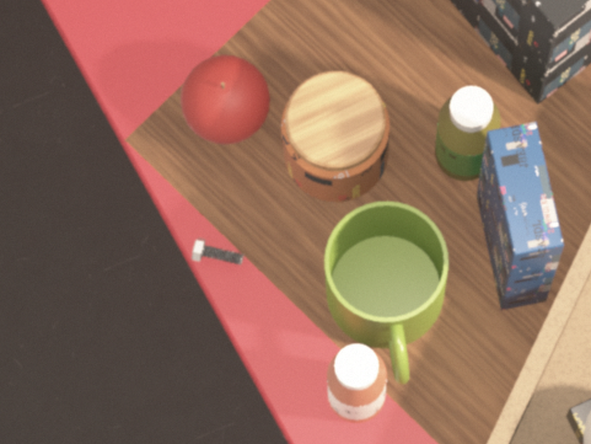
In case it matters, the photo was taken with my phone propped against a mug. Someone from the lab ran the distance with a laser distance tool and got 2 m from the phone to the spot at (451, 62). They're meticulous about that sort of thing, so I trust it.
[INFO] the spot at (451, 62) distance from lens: 2 m
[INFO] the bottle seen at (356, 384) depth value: 1.83 m
